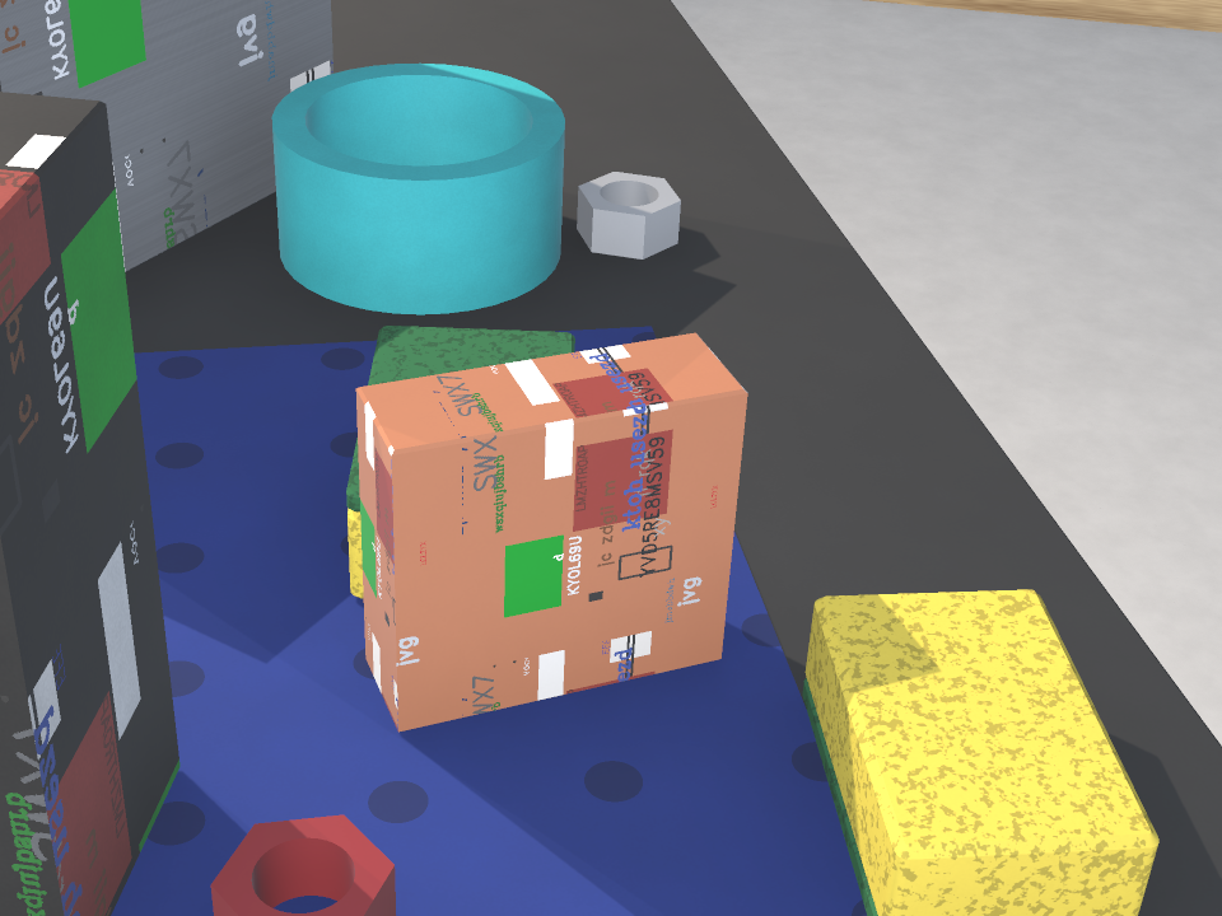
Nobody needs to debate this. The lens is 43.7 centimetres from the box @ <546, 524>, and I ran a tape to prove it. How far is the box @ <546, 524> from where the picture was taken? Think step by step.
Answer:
Distance from the camera = 43.7 cm (your figure)
There's nothing to calculate: the depth is 43.7 cm.
